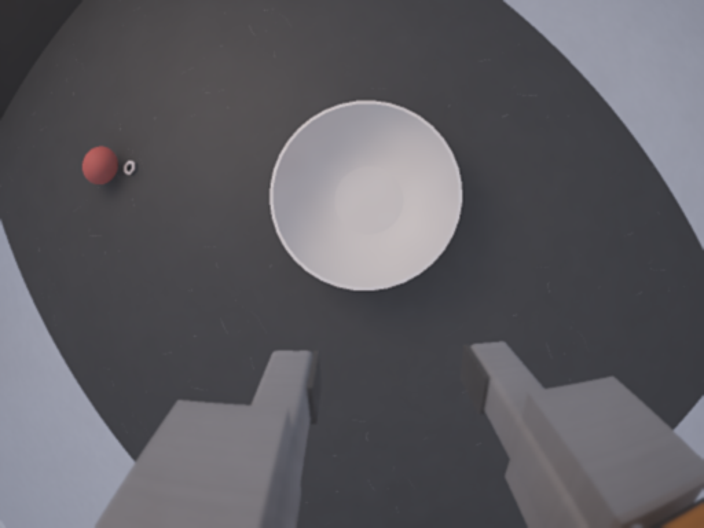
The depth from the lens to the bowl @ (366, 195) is 41 cm.
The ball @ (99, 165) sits 41.4 cm from the camera.
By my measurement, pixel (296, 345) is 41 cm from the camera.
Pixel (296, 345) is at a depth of 41 cm.
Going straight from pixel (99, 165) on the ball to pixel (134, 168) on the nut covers 5 cm.
